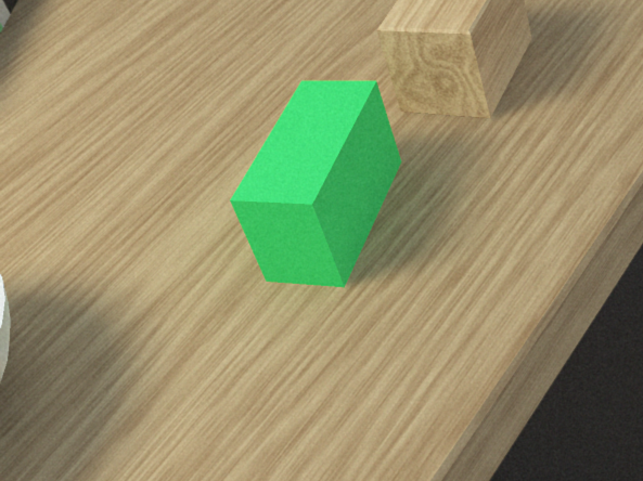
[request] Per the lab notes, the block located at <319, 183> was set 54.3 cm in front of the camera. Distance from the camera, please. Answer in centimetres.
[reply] The stated value is 54.3 cm.
